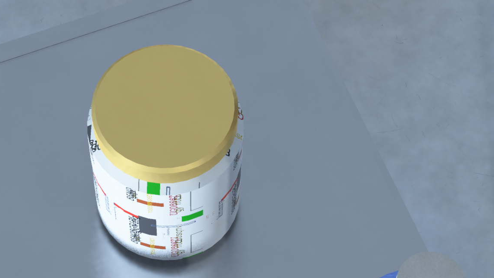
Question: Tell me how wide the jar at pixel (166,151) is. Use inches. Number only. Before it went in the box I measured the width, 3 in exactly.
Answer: 3

